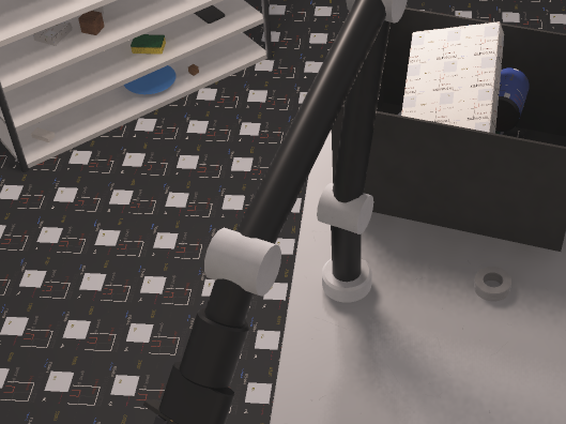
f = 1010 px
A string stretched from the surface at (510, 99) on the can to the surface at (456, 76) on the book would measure 0.1 meters.
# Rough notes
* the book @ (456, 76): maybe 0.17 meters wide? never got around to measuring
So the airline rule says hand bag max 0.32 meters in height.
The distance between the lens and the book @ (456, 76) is 1.68 meters.
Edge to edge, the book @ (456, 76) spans 0.16 meters.
